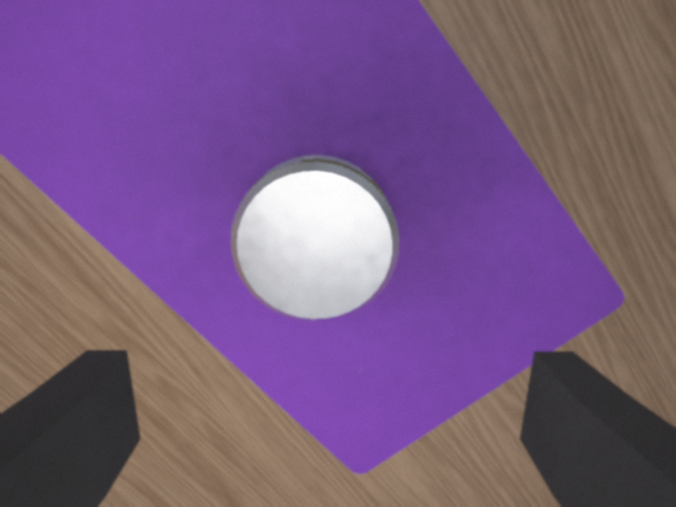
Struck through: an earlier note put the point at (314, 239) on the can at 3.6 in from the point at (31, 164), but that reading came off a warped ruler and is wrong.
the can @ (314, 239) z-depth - 8.3 in
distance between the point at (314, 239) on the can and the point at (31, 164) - 6.4 in
